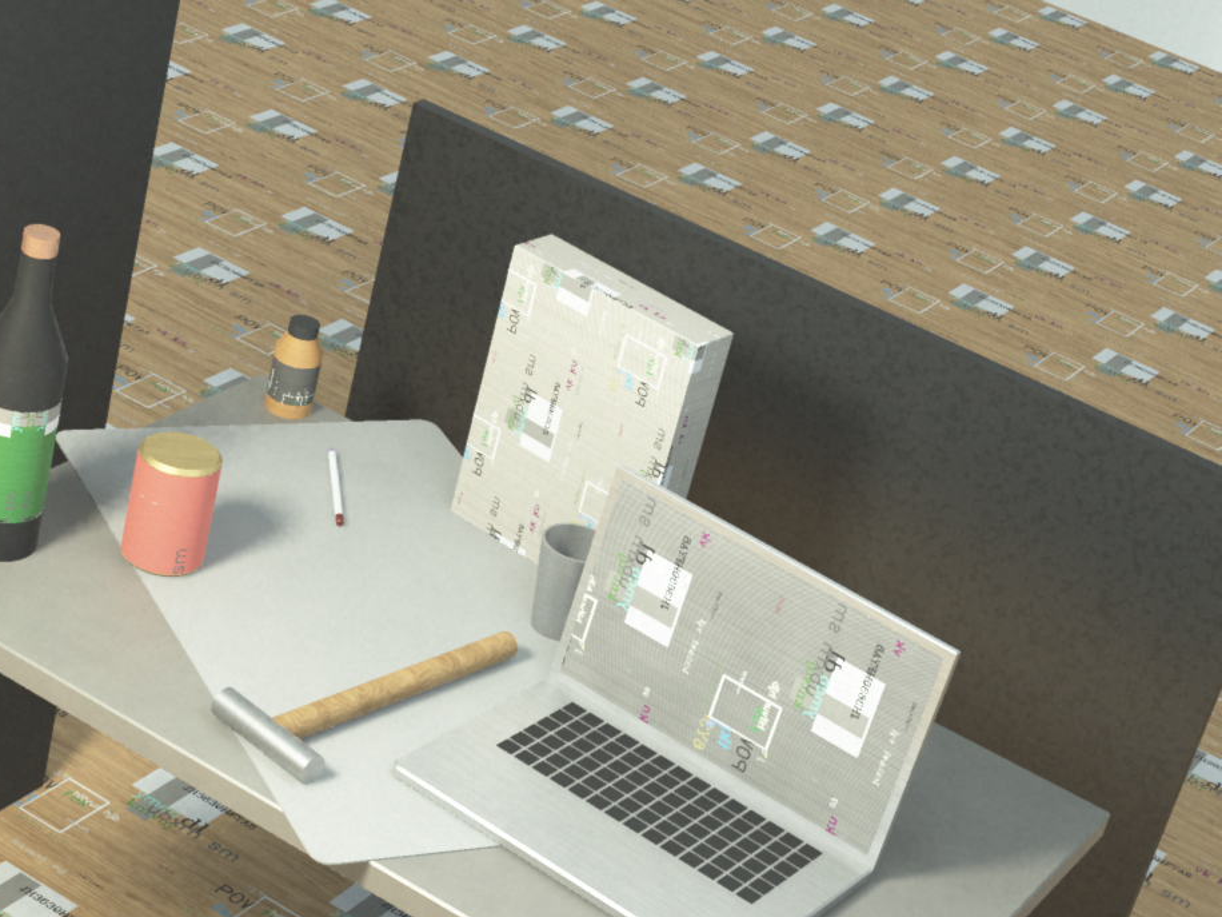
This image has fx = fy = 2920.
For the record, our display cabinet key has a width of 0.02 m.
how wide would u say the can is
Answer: about 0.07 m
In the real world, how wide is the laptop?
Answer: about 0.34 m
